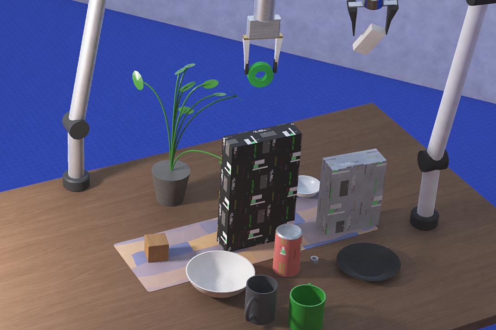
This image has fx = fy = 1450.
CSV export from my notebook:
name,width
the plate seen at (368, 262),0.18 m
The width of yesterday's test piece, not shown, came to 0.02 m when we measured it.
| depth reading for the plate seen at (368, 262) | 4.13 m |
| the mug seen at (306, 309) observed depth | 3.81 m |
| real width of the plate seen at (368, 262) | 0.18 m |
